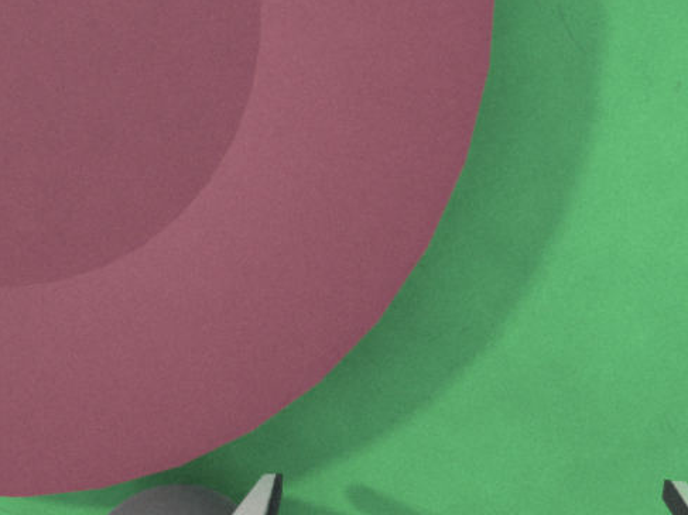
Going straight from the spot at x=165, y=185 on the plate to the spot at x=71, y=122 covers 2.2 centimetres.
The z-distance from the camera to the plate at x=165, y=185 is 15.8 centimetres.
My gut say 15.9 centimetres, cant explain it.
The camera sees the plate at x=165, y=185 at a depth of 15.8 centimetres.
